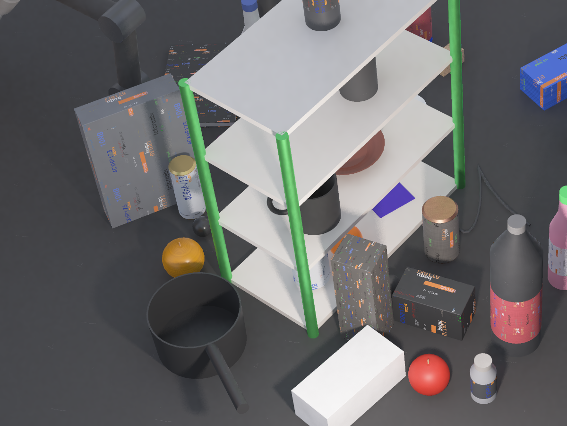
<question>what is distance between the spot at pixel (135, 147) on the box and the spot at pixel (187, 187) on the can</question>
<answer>approximately 0.4 ft</answer>
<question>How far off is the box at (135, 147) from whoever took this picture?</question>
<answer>approximately 9.3 ft</answer>
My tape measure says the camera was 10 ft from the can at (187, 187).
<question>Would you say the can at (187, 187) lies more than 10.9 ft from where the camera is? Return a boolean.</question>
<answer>false</answer>
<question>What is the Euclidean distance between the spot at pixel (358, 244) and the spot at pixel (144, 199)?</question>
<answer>approximately 1.9 ft</answer>
